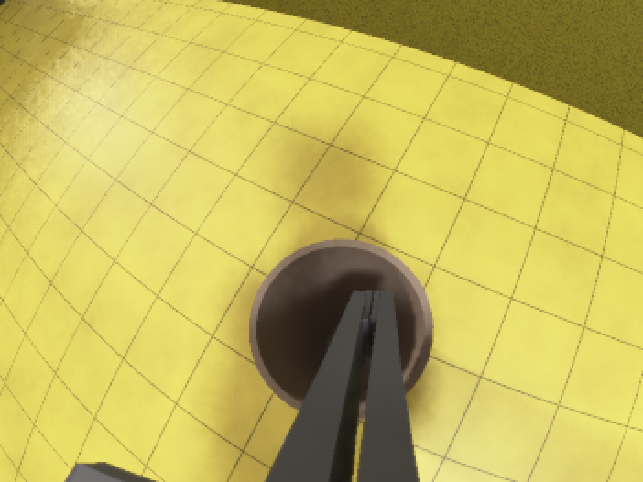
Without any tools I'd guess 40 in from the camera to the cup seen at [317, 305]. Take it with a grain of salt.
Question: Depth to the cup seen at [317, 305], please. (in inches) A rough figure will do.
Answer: 8 in

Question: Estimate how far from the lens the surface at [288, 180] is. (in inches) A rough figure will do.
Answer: 11 in

